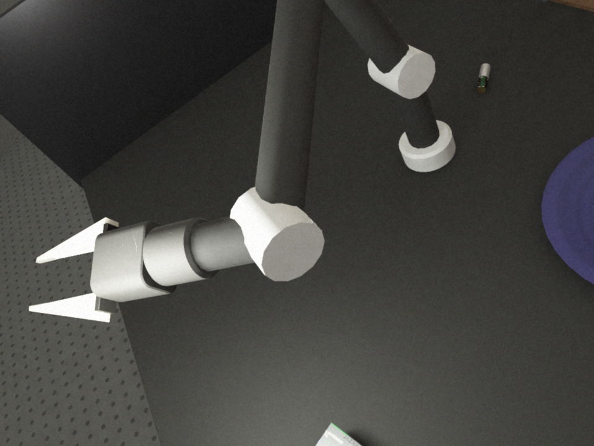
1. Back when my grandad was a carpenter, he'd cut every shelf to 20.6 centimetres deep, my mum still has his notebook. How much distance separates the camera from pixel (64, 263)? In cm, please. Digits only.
247.3
